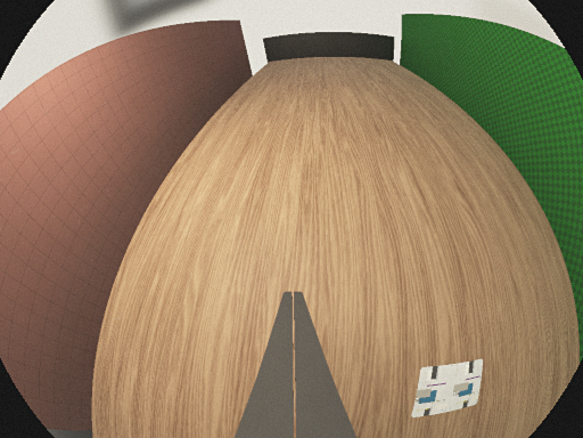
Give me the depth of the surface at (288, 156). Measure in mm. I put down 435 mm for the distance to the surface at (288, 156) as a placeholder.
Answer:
327
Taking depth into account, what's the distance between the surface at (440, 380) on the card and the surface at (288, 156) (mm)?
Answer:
371
